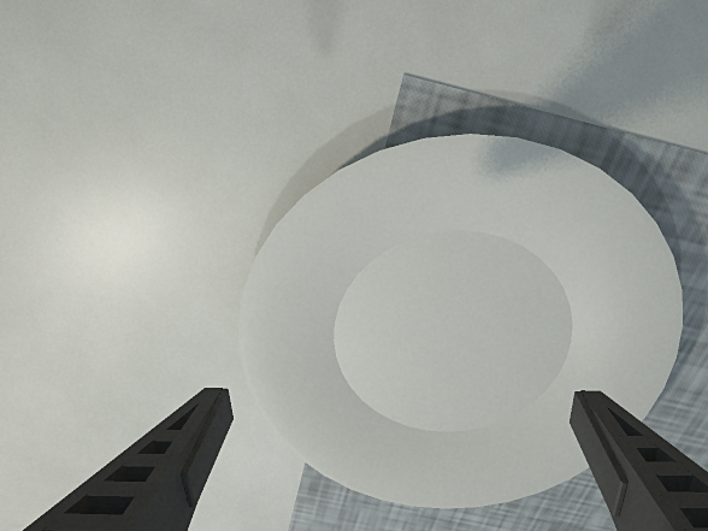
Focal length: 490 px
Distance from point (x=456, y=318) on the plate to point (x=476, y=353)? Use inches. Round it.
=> 1
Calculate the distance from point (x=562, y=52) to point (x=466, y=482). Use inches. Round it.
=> 8
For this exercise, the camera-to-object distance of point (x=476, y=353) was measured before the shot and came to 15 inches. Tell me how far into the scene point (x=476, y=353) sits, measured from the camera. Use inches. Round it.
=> 15
